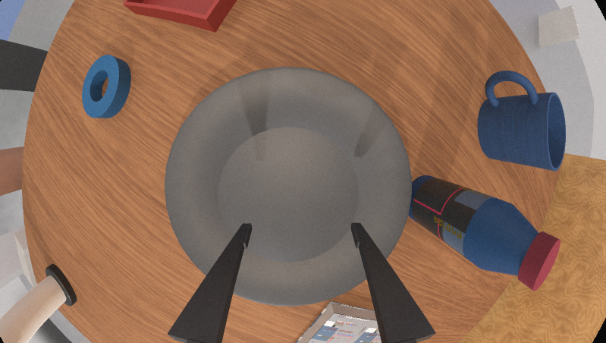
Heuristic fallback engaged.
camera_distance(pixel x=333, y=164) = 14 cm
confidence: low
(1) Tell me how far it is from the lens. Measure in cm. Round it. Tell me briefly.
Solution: The distance from the camera to pixel x=333, y=164 is 17 cm.
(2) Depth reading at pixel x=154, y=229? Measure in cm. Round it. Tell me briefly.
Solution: In camera coordinates, pixel x=154, y=229 has a depth of 17 cm.
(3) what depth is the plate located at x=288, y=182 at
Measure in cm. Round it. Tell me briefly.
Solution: The range from the camera to the plate located at x=288, y=182 is 17 cm.
